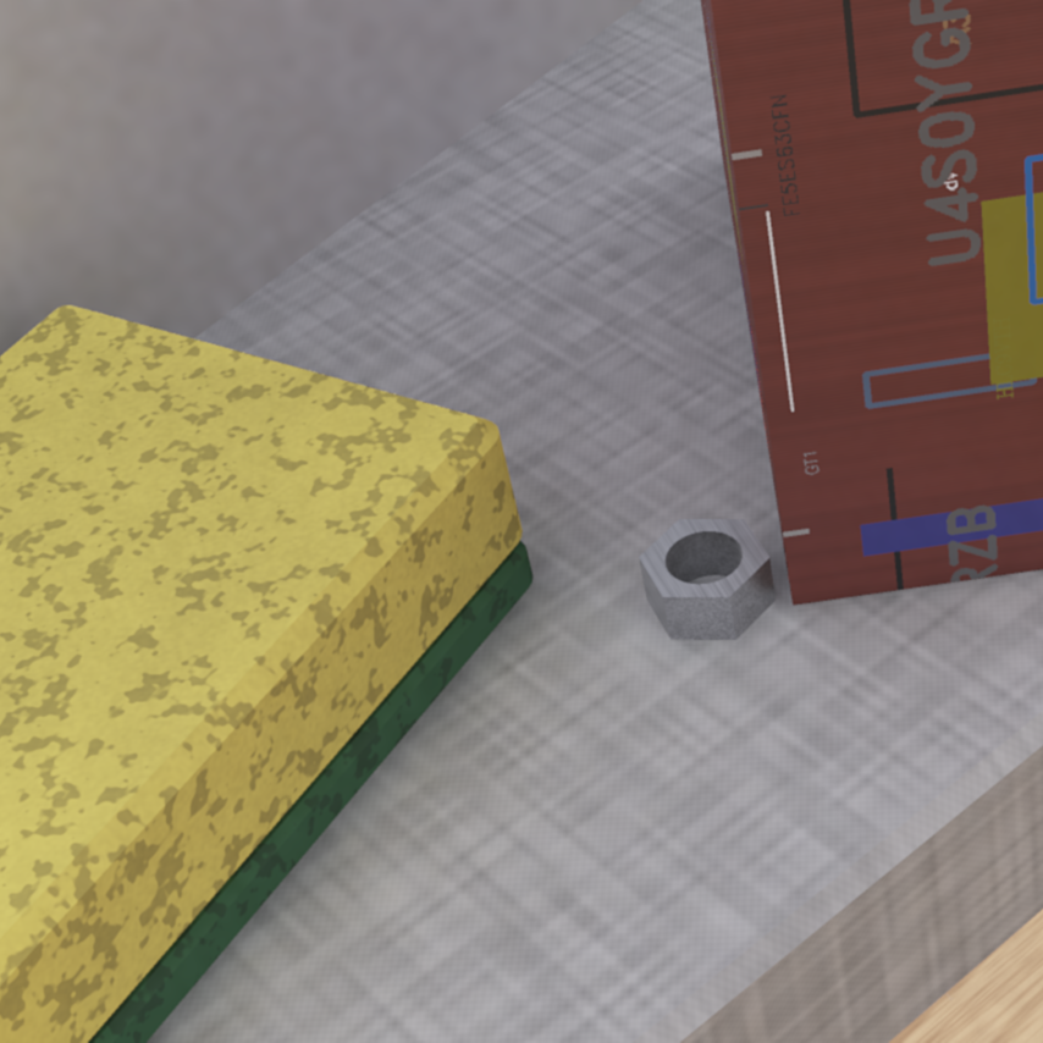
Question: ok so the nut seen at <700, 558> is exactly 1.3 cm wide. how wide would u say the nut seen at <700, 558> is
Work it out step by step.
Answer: True size: about 1.3 cm (as stated)
Answer: 1.3 cm
